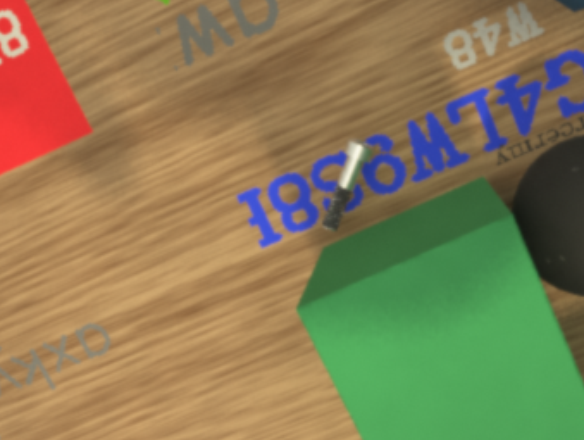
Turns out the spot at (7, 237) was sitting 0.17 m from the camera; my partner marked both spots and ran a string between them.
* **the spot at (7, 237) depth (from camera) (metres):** 0.17
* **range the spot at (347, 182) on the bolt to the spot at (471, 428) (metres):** 0.057
